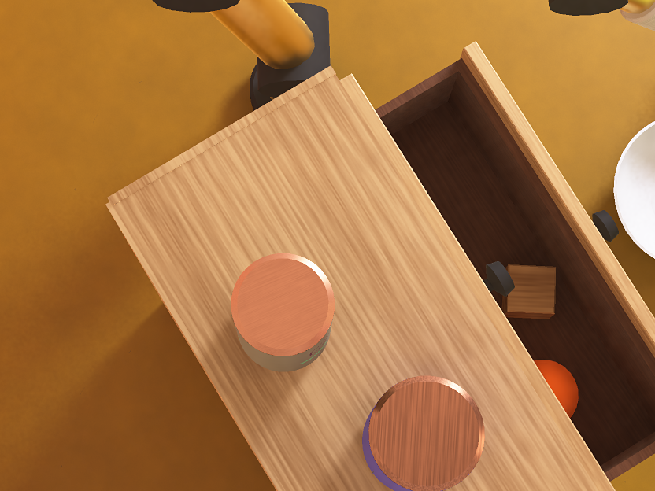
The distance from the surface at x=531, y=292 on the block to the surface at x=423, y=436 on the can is 389 mm.
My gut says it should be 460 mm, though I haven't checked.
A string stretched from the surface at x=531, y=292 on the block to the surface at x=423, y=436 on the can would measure 389 mm.
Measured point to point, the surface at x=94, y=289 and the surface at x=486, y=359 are 670 mm apart.
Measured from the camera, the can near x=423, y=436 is 1086 mm away.
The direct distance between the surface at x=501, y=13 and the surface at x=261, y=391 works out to 757 mm.
